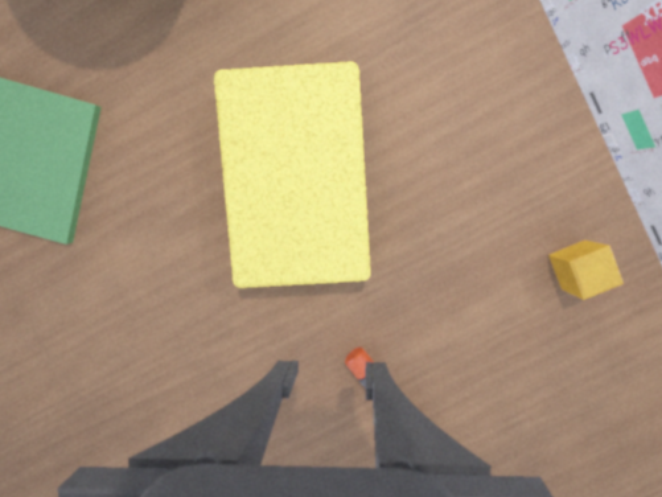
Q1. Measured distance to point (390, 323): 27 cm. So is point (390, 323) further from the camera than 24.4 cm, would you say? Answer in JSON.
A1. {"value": true}

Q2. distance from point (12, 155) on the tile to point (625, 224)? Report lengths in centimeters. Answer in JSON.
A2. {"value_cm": 45.2}

